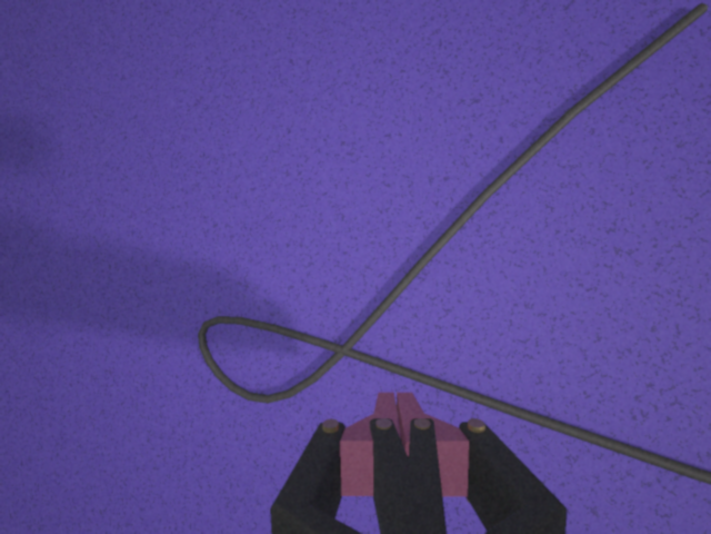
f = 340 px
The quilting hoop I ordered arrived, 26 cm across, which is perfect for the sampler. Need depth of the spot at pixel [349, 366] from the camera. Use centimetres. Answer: Its depth is about 17.2 cm.
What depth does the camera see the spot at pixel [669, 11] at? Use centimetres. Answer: 14.6 cm, roughly.
